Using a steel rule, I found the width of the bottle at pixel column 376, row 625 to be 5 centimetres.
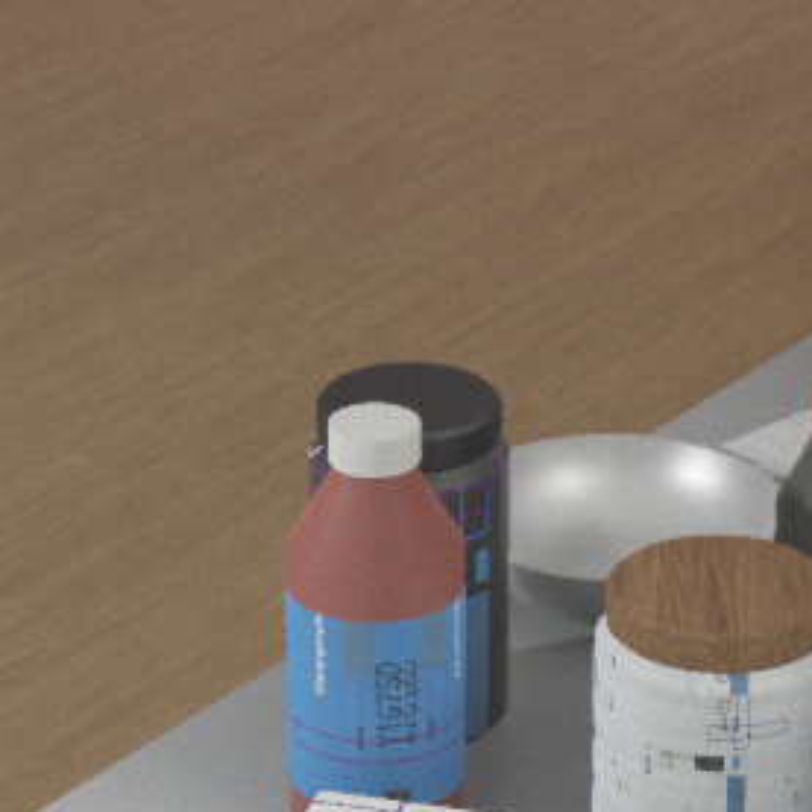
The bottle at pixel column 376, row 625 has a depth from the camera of 138 centimetres.
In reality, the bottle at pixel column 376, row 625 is 5 centimetres wide.
